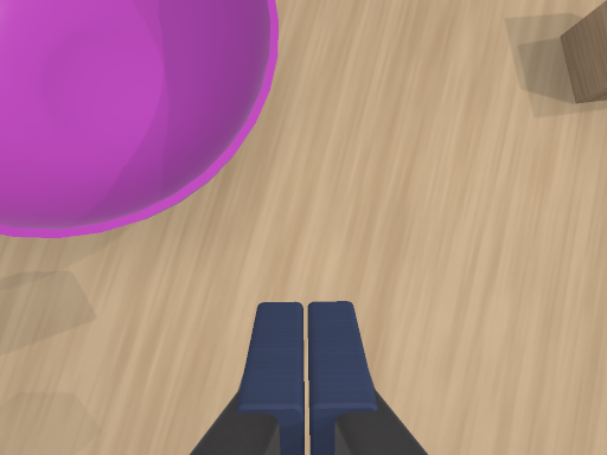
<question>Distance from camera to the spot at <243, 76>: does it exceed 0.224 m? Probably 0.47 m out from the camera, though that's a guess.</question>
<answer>no</answer>
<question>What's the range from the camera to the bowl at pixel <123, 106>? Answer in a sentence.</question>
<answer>The bowl at pixel <123, 106> sits 0.176 m from the camera.</answer>
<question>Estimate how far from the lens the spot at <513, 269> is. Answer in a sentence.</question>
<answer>The camera is separated from the spot at <513, 269> by 0.194 m.</answer>
